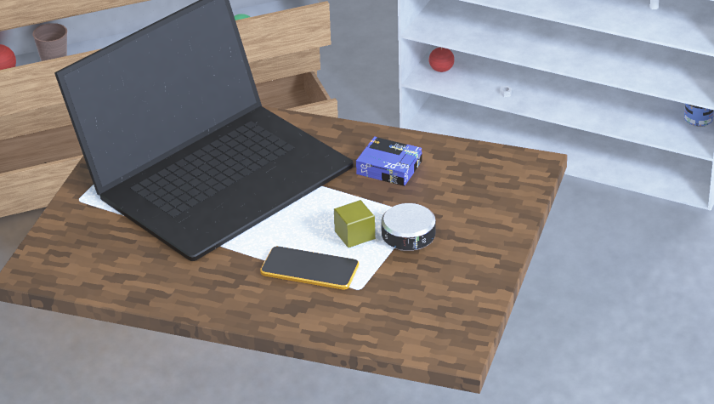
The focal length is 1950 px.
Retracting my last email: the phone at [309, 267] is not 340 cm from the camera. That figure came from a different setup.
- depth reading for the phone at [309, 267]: 301 cm
